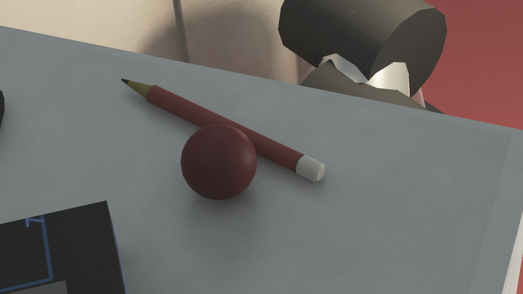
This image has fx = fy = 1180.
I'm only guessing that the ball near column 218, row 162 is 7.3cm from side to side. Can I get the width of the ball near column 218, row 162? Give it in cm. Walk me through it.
Depth ≈ 42.2 cm
Edges: (191, 189), (245, 135)
Apparent span = sqrt((245 - 191)^2 + (189 - 135)^2) = 76 px
Actual span = depth * apparent span / focal length = 42.2 * 76 / 1180 = 2.7 cm
